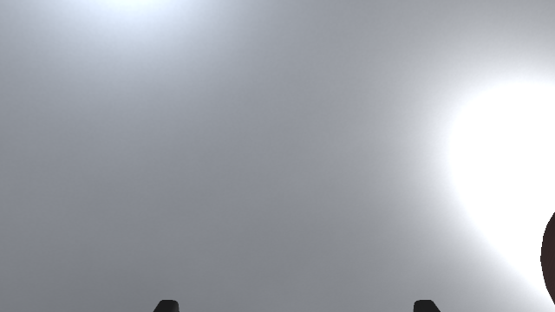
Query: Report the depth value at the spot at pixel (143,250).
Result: About 0.15 metres
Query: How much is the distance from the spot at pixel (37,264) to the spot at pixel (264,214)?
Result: About 0.07 metres
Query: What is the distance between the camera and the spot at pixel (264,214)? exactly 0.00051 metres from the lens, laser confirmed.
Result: About 0.16 metres, going by the photo. Is 0.00051 metres a typo?
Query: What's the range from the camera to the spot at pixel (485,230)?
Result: About 0.18 metres
